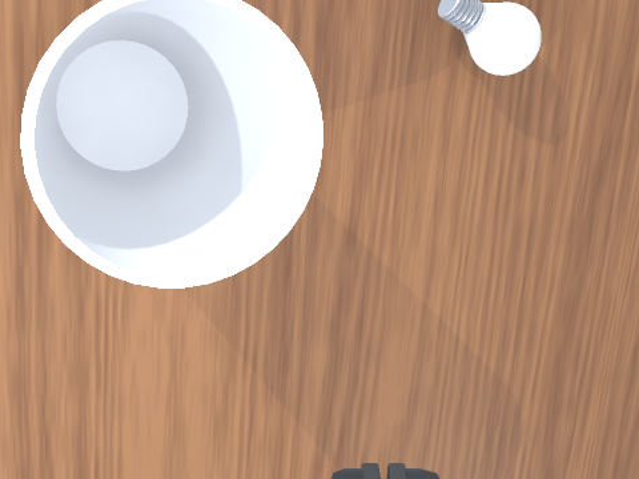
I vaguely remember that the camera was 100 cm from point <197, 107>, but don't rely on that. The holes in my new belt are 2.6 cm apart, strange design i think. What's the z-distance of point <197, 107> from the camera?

around 27.7 cm

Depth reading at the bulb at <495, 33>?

around 30.5 cm

